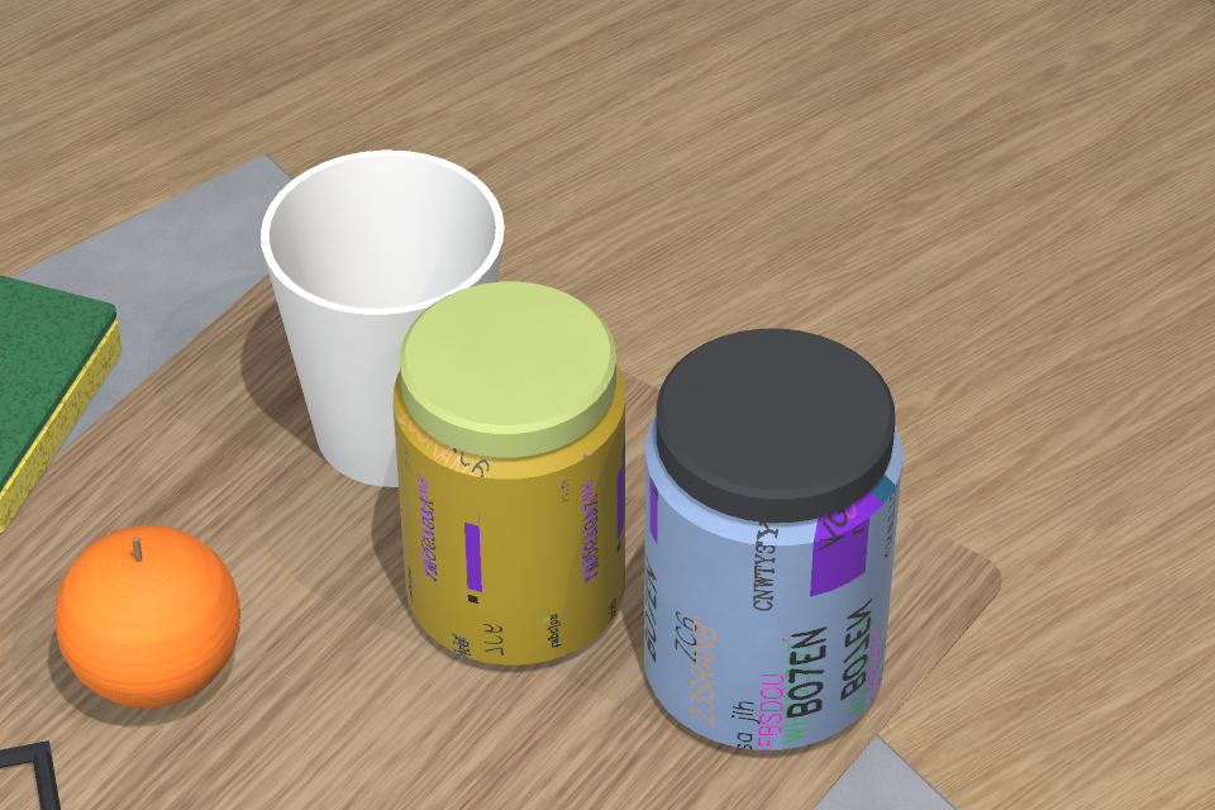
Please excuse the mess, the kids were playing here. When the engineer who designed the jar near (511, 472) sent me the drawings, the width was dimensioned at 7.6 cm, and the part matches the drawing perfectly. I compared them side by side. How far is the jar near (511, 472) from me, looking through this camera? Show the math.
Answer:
Physical size = 7.6 cm (given)
Edges: (398, 473), (624, 473)
Size in pixels = 624 − 398 = 226 px
Focal length ≈ 3290 px
Depth = focal length × physical size ÷ size in pixels = 3290 × 7.6 ÷ 226 = 110.6 cm
